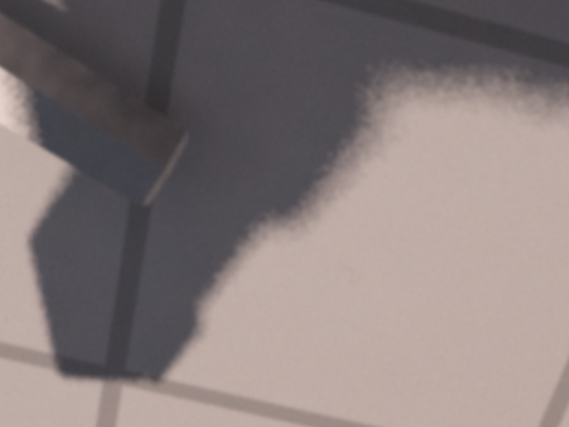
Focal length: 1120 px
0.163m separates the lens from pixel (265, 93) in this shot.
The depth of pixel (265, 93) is 0.163m.
